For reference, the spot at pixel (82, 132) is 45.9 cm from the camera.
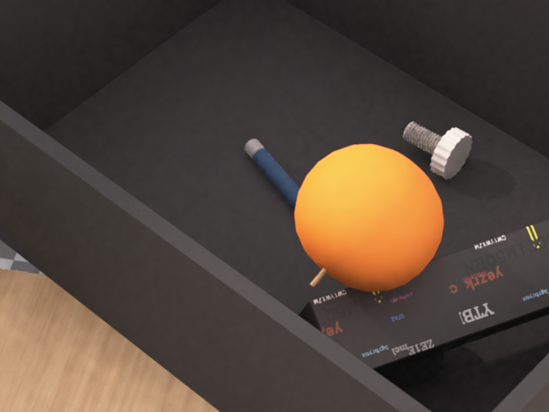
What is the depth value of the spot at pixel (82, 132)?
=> 45.9 cm.
